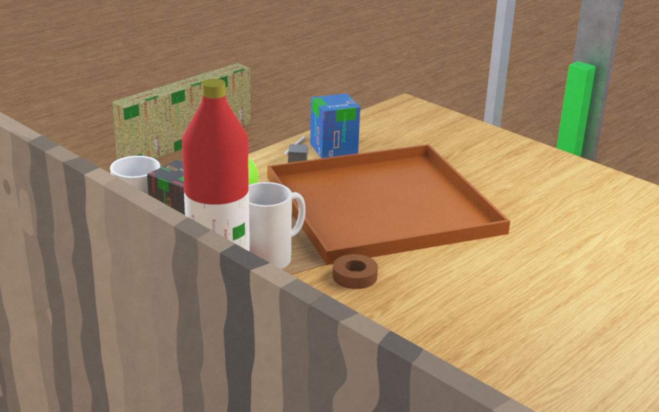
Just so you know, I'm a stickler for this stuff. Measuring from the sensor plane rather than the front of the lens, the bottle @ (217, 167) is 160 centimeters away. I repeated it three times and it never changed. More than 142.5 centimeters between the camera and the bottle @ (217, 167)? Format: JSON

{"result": true}

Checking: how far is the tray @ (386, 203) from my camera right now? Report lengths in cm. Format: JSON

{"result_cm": 206}

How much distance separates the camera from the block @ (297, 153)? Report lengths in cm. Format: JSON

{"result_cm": 218}

